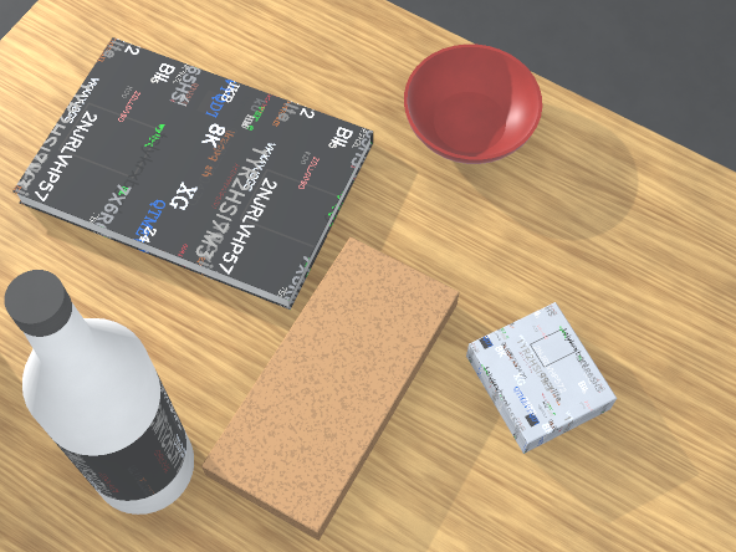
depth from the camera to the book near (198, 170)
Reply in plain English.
The range from the camera to the book near (198, 170) is 91.9 cm.
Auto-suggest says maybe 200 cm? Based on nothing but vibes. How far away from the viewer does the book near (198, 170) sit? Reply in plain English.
Seen from the camera, the book near (198, 170) lies at a depth of 91.9 cm.
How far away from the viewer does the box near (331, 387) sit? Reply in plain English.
Relative to the camera, the box near (331, 387) sits at a depth of 82.9 cm.
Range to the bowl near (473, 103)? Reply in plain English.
In camera coordinates, the bowl near (473, 103) has a depth of 96.7 cm.
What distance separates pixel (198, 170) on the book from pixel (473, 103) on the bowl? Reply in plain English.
Measured point to point, pixel (198, 170) on the book and pixel (473, 103) on the bowl are 24.5 cm apart.
